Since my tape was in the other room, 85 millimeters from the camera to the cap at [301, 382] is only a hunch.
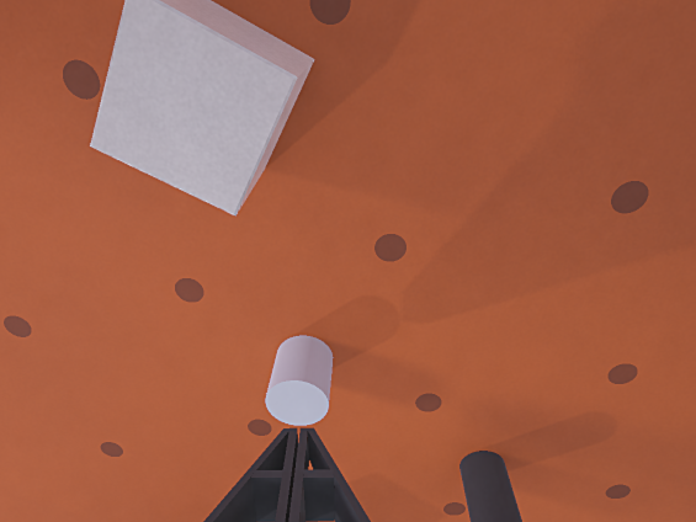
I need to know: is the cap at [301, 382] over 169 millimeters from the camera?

No.

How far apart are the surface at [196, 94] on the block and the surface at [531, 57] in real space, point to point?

Roughly 66 millimeters.

